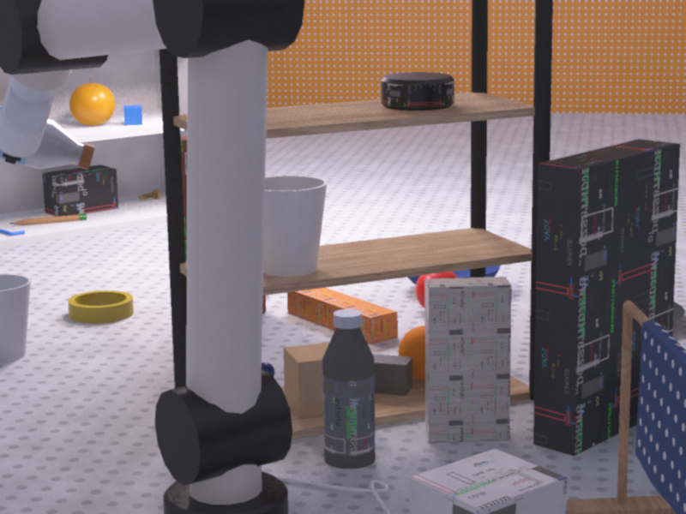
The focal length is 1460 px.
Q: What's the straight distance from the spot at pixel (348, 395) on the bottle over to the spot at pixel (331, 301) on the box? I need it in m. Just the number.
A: 0.53
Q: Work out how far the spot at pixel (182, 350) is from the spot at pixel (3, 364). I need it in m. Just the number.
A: 0.33
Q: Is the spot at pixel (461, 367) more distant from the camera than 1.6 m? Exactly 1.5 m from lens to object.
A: No
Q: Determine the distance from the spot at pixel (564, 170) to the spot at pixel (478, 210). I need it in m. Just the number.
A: 0.31
